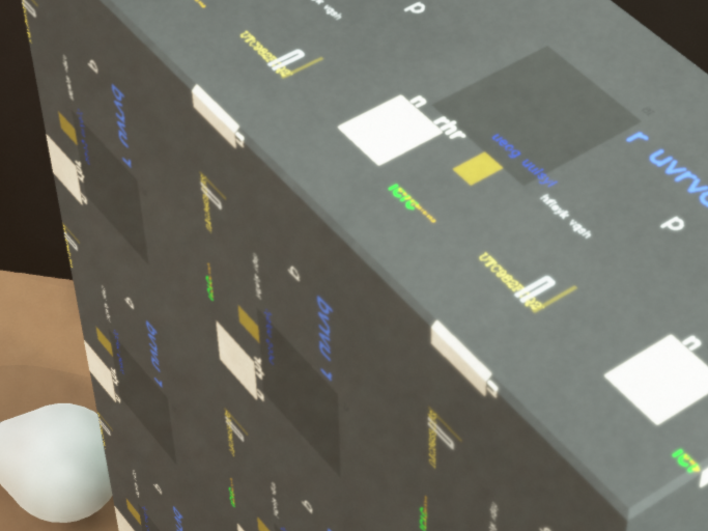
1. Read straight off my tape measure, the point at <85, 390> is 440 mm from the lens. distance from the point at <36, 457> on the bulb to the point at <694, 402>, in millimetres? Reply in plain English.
It comes to 232 mm.
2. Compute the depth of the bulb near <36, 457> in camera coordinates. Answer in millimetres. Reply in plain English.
The depth is 397 mm.
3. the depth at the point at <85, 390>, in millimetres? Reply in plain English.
It's 440 mm away.
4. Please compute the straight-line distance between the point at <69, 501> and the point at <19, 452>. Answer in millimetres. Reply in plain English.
I get 15 mm.
